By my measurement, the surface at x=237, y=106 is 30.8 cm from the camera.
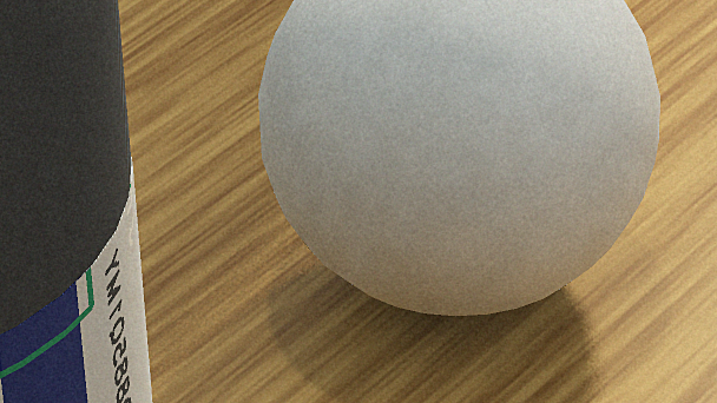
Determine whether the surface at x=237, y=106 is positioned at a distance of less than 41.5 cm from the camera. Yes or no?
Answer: yes
